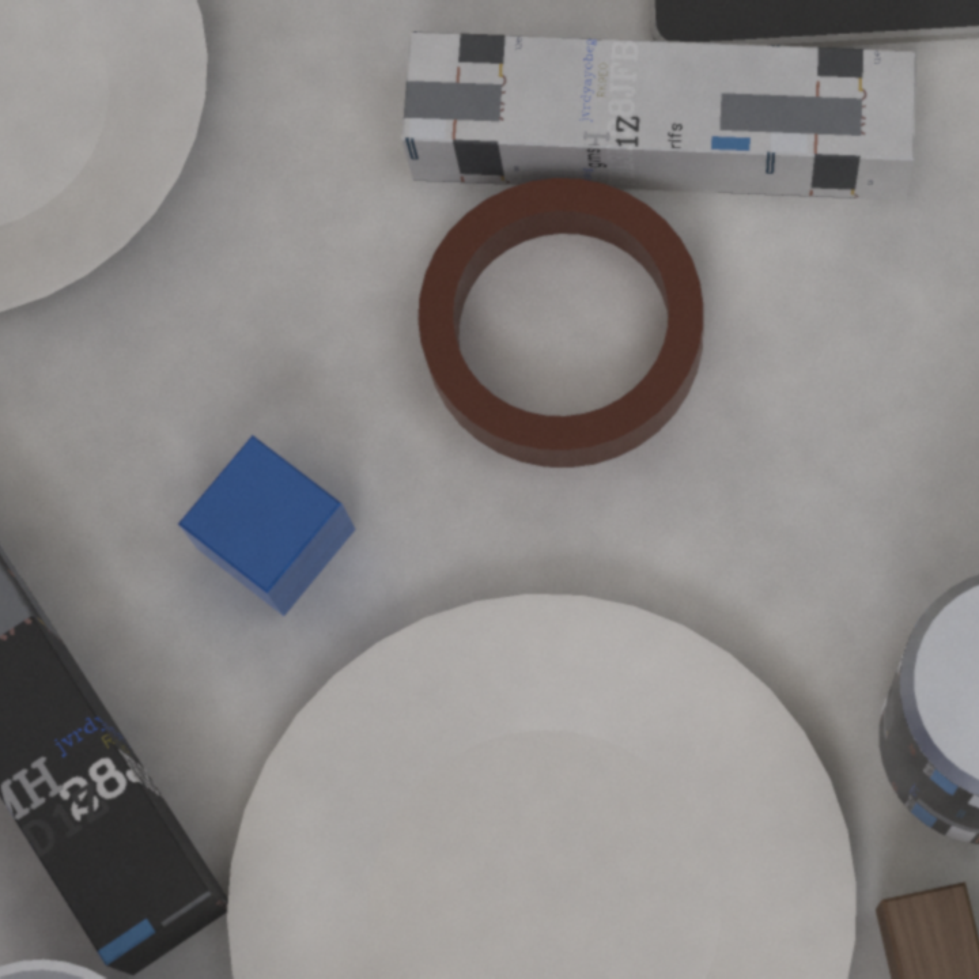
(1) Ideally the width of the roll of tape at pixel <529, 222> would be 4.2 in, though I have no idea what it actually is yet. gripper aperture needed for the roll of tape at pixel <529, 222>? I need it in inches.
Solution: 3.9
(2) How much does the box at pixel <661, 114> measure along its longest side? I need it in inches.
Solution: 7.1
